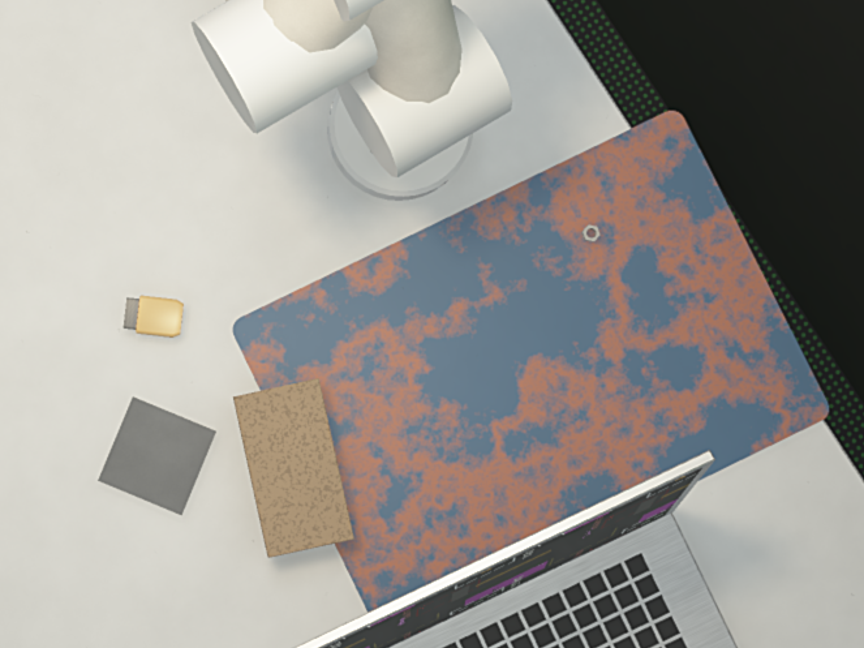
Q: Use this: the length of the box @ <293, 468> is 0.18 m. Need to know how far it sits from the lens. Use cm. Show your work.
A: Real span = 18.0 cm (as stated)
Edges: (276, 387), (310, 547)
Span in the image = sqrt((310 - 276)^2 + (547 - 387)^2) = 164 px
Focal length ≈ 1690 px
Depth = focal length * real span / span in the image = 1690 * 18.0 / 164 = 185.5 cm
